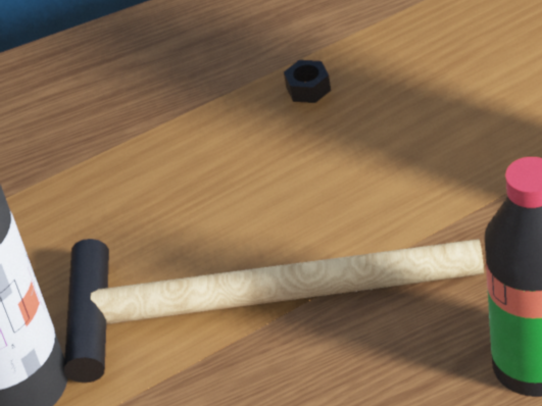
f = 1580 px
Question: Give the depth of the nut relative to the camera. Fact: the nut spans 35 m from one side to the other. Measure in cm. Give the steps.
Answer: 35 m can't be right, so I'll go by the picture.
Physical size ≈ 3.5 cm
Edges: (285, 81), (329, 81)
Size in pixels = 329 − 285 = 44 px
Distance = focal length × physical size ÷ size in pixels = 1580 × 3.5 ÷ 44 = 125.7 cm
